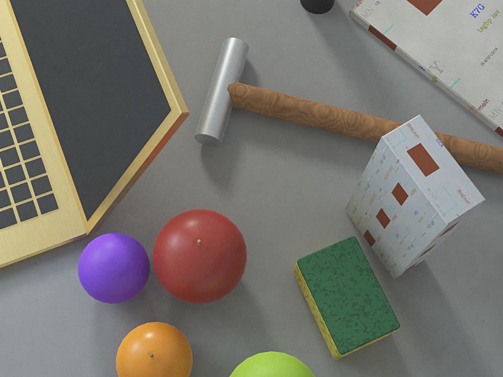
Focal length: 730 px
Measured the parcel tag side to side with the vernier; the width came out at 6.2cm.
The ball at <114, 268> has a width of 5.9cm.
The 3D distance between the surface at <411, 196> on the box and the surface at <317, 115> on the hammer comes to 18.5cm.
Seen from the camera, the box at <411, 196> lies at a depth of 55.3cm.
